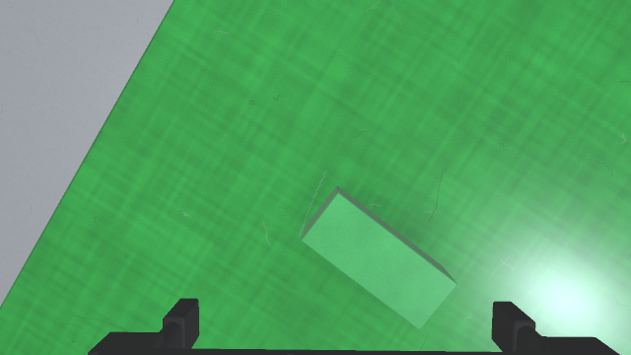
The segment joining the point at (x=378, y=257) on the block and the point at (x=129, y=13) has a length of 1183 mm.
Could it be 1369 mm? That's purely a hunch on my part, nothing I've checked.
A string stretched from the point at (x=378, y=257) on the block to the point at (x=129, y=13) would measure 1183 mm.
